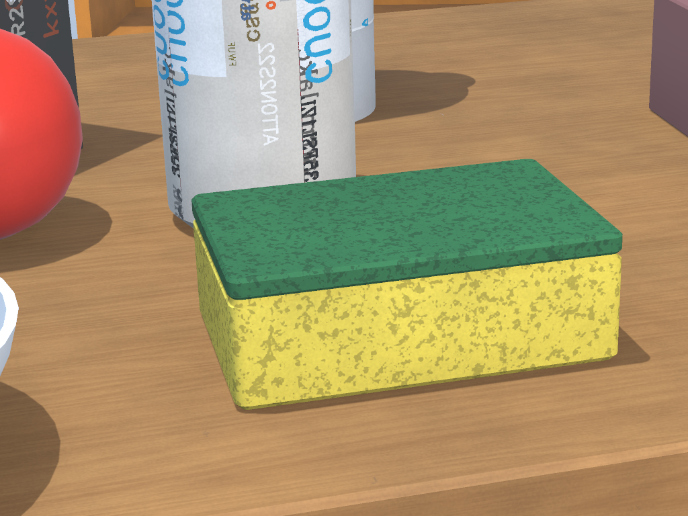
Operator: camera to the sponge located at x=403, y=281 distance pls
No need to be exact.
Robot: Roughly 39 centimeters
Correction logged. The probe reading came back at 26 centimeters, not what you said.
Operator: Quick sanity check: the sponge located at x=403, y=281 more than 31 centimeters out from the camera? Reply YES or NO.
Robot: NO
